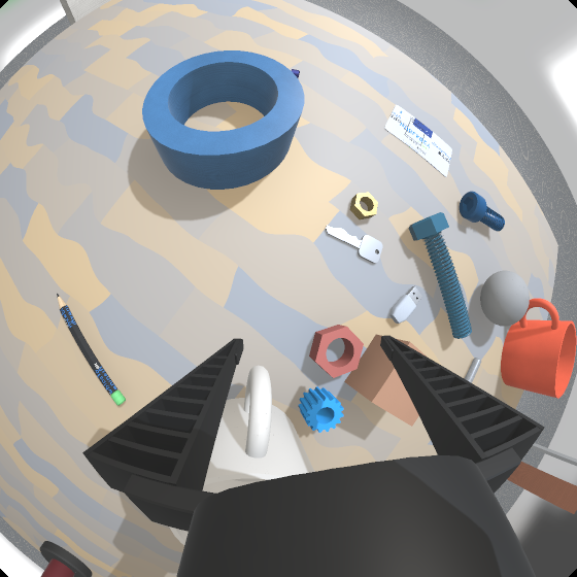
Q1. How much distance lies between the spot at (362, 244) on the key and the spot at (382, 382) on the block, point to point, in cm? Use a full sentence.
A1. In the real scene, the spot at (362, 244) on the key and the spot at (382, 382) on the block are separated by 10.3cm, point to point.

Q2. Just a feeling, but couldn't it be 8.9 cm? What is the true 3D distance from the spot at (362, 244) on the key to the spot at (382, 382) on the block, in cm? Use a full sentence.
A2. From the spot at (362, 244) on the key to the spot at (382, 382) on the block it is 10.3cm.

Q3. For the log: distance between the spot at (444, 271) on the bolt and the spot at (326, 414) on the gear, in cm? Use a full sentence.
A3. The segment joining the spot at (444, 271) on the bolt and the spot at (326, 414) on the gear has a length of 14.9cm.

